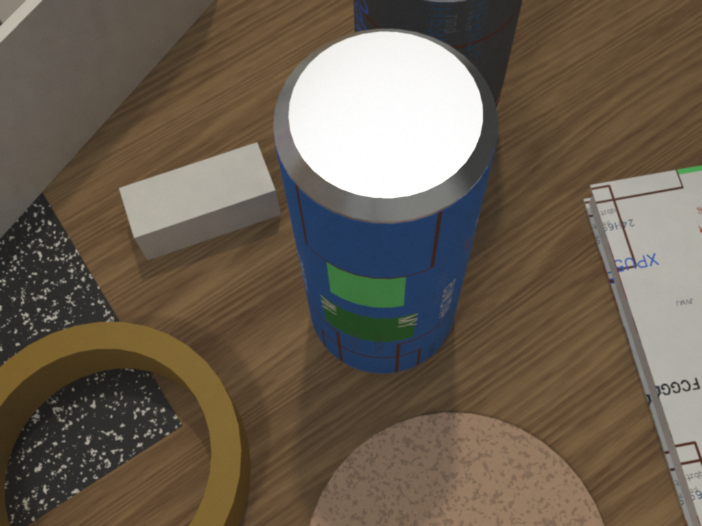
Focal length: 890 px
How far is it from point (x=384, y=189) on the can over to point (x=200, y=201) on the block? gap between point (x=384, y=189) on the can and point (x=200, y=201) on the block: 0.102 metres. 0.102 metres
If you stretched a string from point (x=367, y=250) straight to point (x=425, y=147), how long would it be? 0.021 metres
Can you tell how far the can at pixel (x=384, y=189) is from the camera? 0.142 metres
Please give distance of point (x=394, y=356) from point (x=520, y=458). 0.04 metres
